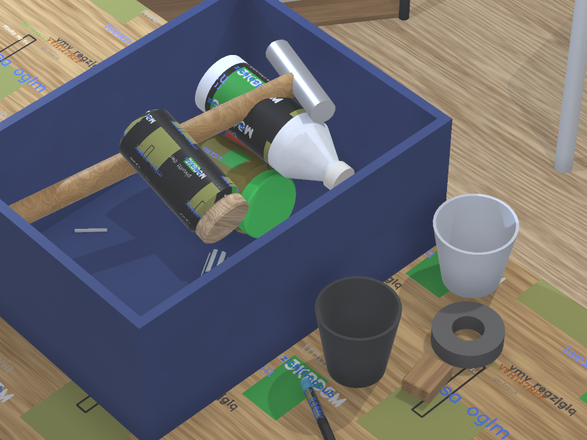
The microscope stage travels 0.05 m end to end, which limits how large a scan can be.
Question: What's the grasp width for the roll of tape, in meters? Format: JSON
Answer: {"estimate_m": 0.07}

